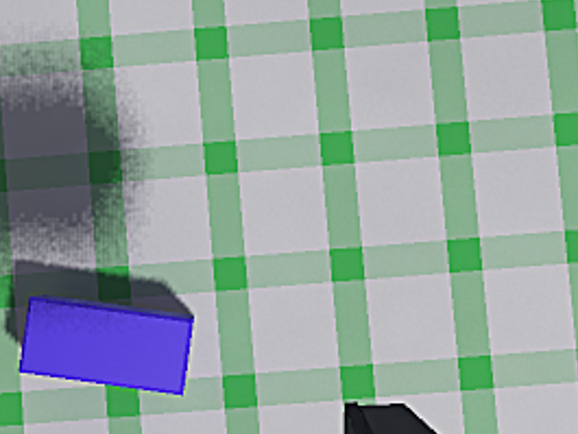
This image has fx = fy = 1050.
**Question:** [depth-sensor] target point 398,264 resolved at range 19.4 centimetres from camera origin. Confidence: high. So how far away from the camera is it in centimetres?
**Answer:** 19.4

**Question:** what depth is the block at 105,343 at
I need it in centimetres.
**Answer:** 17.1

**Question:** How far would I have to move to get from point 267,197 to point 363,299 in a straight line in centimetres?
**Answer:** 2.6

